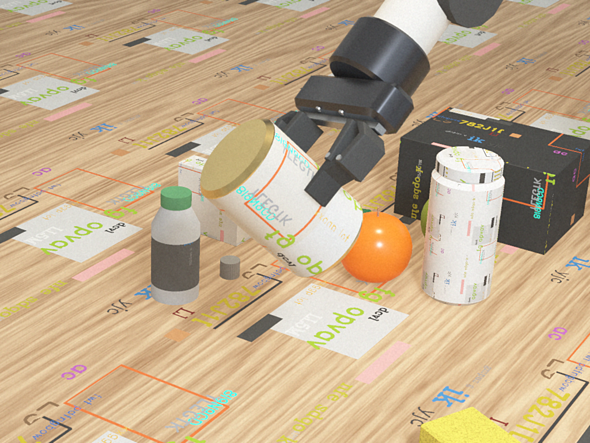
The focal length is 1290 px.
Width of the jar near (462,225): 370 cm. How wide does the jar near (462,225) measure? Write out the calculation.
370 cm can't be right, so I'll go by the picture.
Depth ≈ 126.7 cm
Edge pixels: (426, 222), (497, 230)
Size in the image = √((497 - 426)² + (230 - 222)²) = 71 px
True size = depth × size in the image / focal length = 126.7 × 71 / 1290 = 7.0 cm
